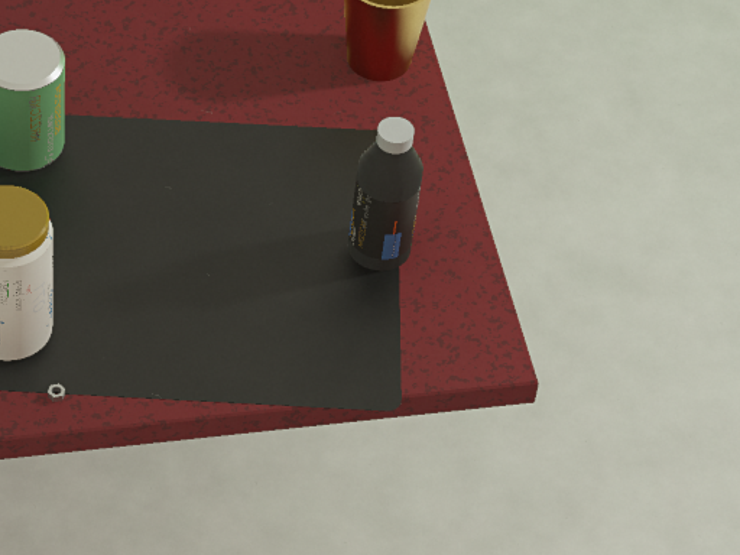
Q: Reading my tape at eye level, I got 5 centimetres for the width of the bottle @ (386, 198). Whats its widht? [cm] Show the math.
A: Physical span ~ 5.0 cm (as stated)
There's nothing to calculate: the width is 5.0 cm.
